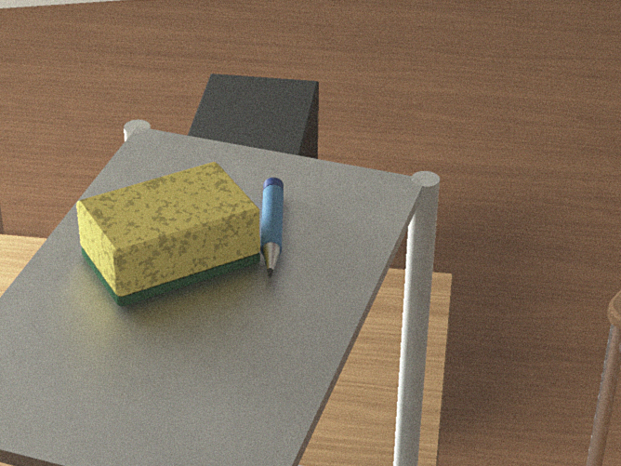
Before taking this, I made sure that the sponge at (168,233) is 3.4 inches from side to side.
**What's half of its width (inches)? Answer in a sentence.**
That would be 1.7 inches.

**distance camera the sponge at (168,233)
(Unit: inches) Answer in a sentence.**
In camera coordinates, the sponge at (168,233) has a depth of 40.1 inches.

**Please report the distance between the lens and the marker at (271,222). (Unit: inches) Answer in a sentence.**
Seen from the camera, the marker at (271,222) lies at a depth of 42.7 inches.

